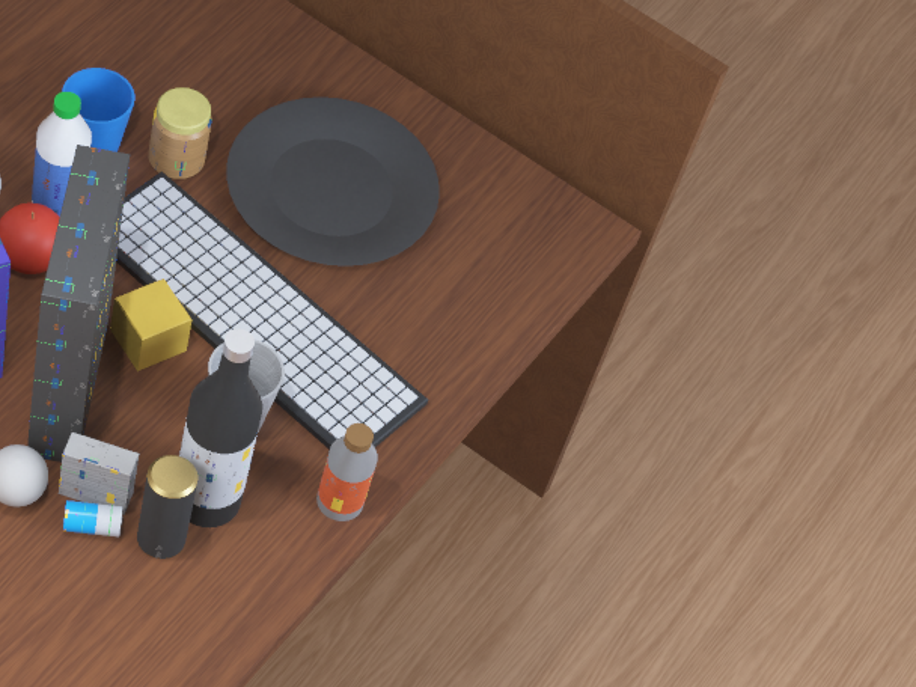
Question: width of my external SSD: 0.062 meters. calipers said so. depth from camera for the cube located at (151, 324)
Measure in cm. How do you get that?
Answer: Physical span ≈ 8.6 cm
Edges: (116, 338), (184, 310)
Span in pixels = √((184 - 116)² + (338 - 310)²) = 74 px
Focal length ≈ 2450 px
Depth = focal length · physical span / span in pixels = 2450 · 8.6 / 74 = 284.7 cm
